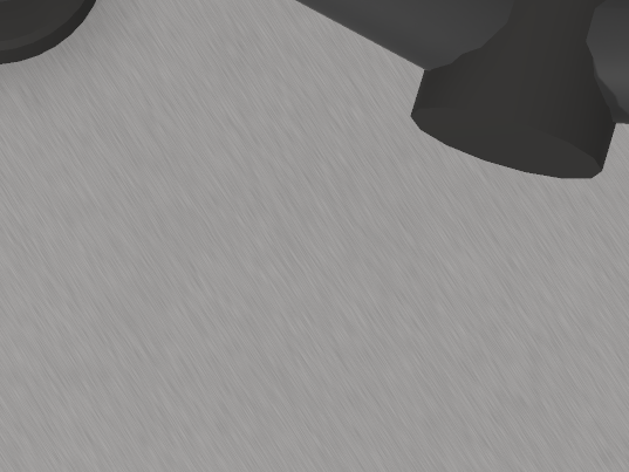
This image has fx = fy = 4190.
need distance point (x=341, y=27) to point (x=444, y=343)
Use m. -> 0.2
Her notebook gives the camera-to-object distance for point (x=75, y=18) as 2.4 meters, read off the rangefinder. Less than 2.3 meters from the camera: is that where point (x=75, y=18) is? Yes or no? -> No.
